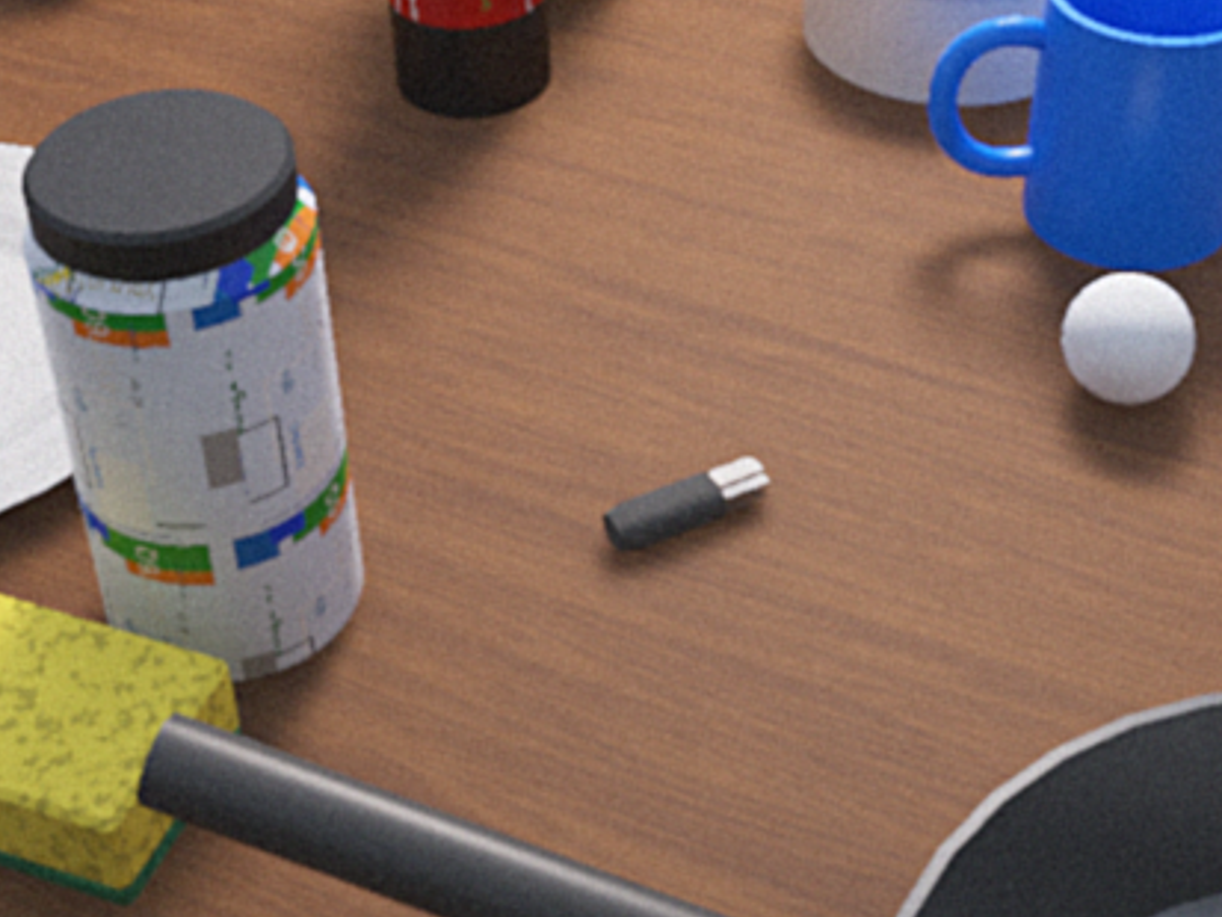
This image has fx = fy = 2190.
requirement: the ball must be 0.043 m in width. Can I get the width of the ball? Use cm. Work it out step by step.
Depth ≈ 66.8 cm
Edges: (1063, 338), (1193, 338)
Size in pixels = 1193 − 1063 = 130 px
Physical size = depth × size in pixels ÷ focal length = 66.8 × 130 ÷ 2190 = 4.0 cm
